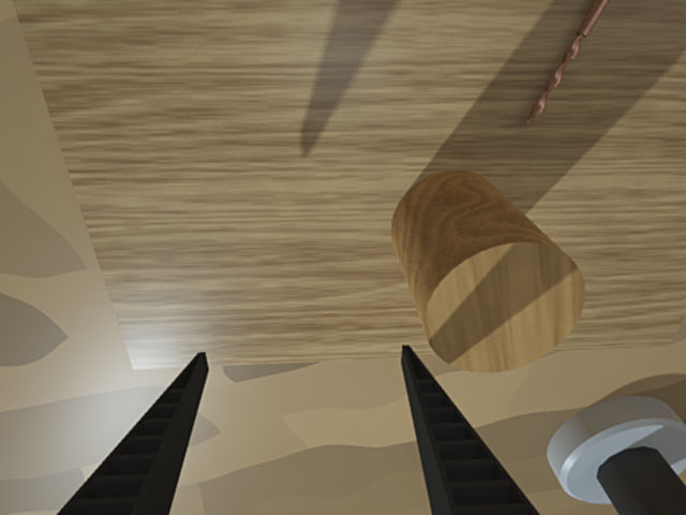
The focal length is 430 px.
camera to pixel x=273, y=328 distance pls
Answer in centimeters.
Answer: approximately 23.2 centimetres
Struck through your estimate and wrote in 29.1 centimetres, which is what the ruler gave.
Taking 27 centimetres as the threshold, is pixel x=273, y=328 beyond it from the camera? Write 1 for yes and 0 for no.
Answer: 1
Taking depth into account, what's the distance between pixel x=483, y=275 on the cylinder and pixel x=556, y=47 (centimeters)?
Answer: approximately 13 centimetres
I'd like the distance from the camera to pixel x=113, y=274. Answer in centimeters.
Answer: approximately 26.1 centimetres
